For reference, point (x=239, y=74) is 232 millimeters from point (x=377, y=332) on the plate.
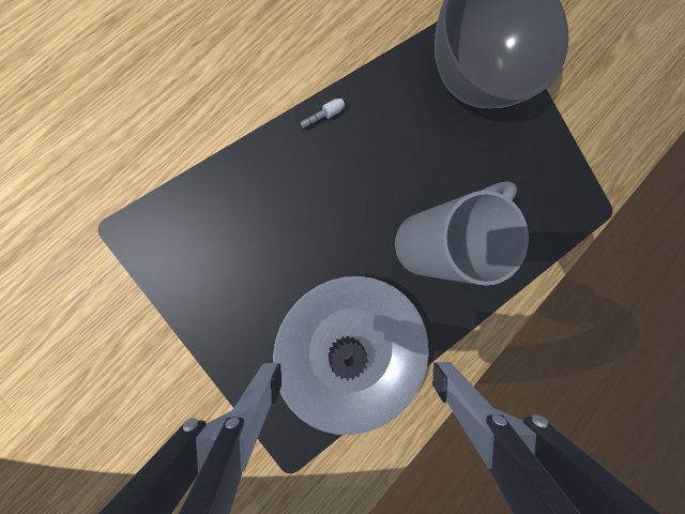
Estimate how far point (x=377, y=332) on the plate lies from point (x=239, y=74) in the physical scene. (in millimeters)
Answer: 232
